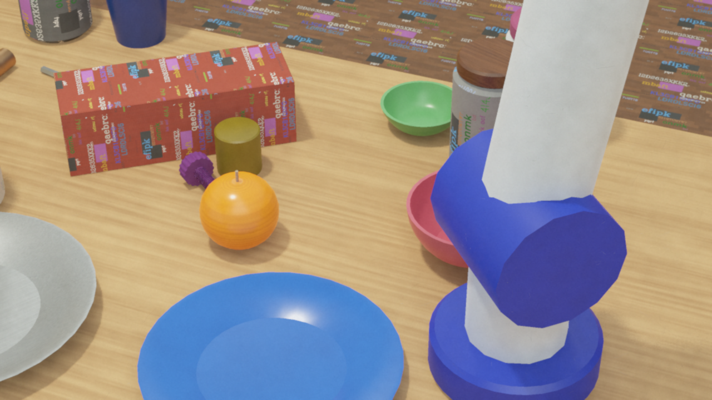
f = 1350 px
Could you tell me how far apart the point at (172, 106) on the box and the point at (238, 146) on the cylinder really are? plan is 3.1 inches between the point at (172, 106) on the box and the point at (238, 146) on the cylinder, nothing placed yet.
2.8 inches

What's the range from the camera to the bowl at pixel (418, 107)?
50.4 inches

